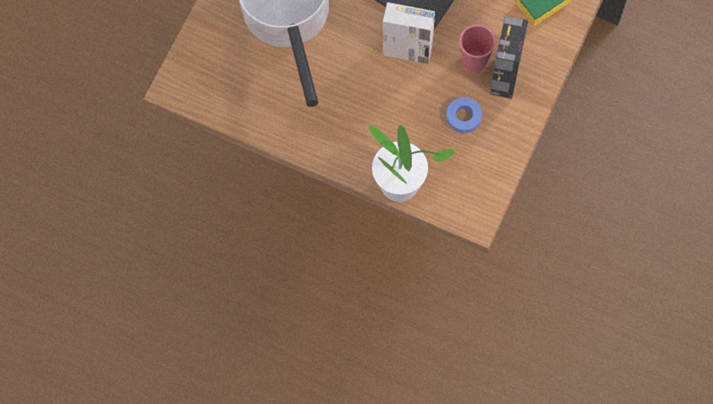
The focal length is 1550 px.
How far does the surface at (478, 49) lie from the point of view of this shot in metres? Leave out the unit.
2.92

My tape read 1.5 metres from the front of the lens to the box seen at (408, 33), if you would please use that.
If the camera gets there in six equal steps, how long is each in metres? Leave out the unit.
0.25

